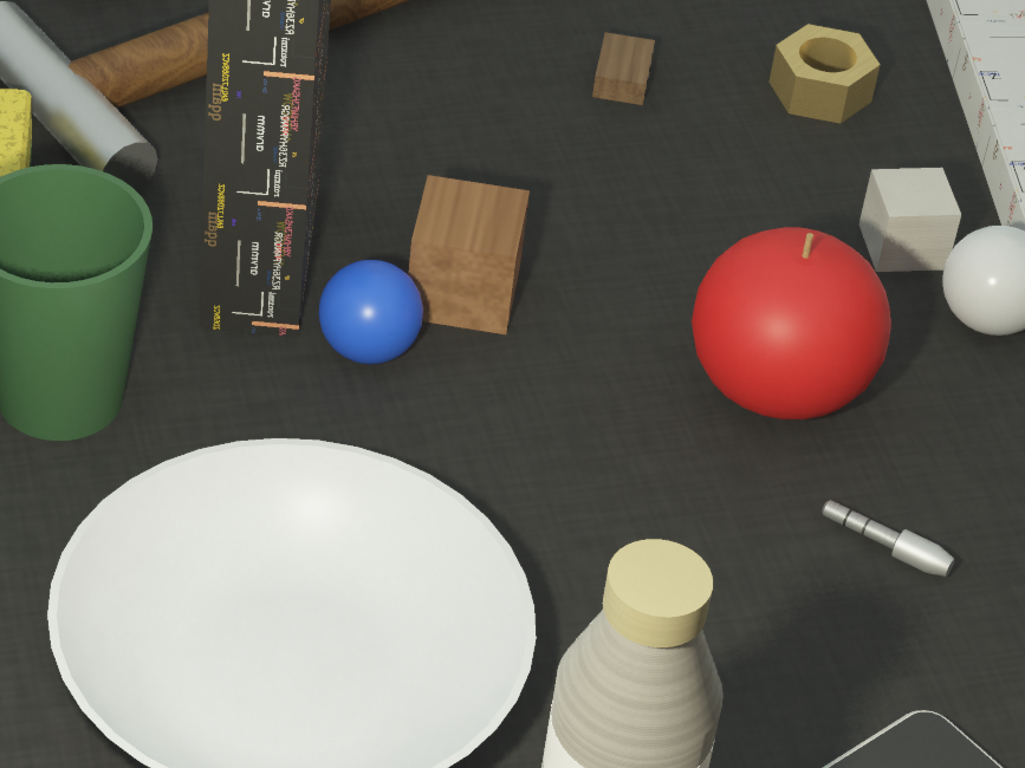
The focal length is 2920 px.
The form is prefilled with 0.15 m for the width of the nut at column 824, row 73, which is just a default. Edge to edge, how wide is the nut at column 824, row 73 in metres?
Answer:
Probably around 0.04 m.
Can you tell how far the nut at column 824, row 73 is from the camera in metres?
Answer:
Close to 1.23 m.
